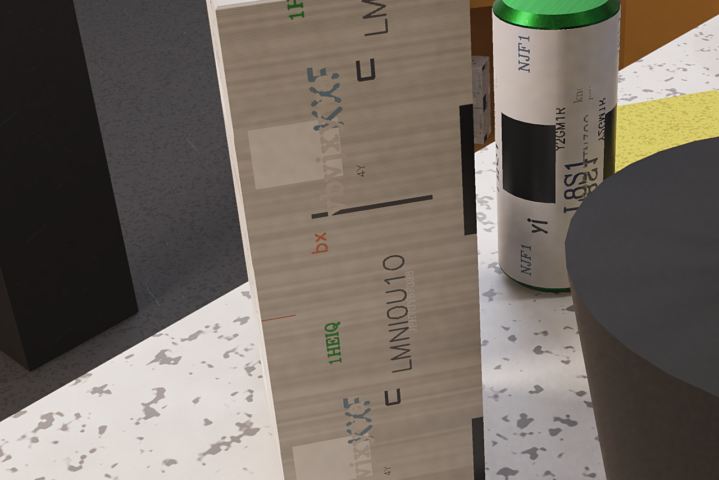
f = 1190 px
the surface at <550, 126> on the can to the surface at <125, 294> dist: 59.3 inches
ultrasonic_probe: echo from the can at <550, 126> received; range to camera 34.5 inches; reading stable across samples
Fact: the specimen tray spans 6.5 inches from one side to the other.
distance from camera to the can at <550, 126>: 34.5 inches
